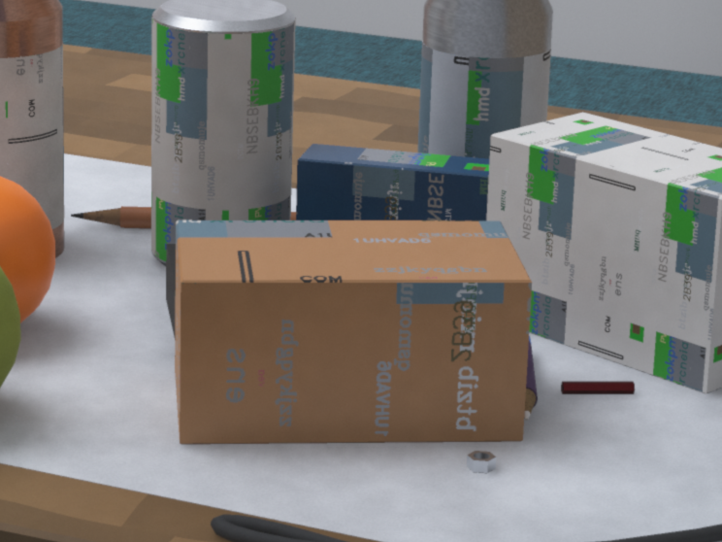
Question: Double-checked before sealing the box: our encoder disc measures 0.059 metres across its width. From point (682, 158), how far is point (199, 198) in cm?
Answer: 22.7

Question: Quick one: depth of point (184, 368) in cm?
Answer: 90.5

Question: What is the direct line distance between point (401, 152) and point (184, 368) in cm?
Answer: 21.9

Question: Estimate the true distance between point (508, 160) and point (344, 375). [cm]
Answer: 16.8

